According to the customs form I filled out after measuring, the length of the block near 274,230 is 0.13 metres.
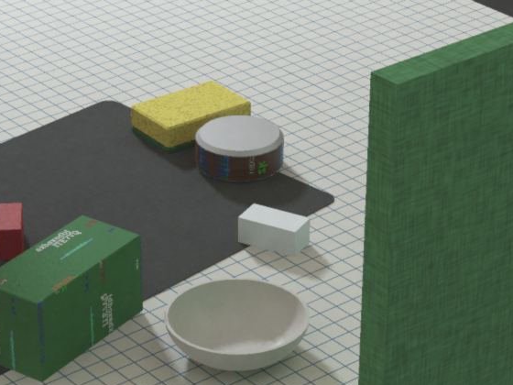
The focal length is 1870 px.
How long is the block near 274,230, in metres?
0.13
